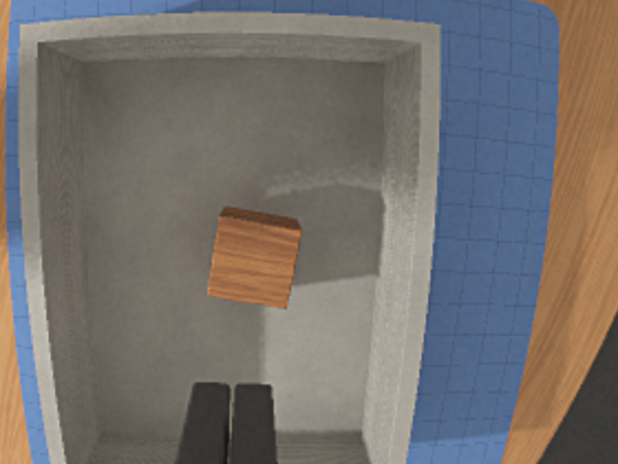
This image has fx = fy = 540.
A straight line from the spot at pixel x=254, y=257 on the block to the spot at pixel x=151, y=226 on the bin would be 64mm long.
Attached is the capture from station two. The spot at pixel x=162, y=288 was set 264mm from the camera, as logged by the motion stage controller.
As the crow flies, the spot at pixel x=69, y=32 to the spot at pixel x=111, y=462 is 207mm.
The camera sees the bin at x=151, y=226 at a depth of 258mm.
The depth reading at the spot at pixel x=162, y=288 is 264mm.
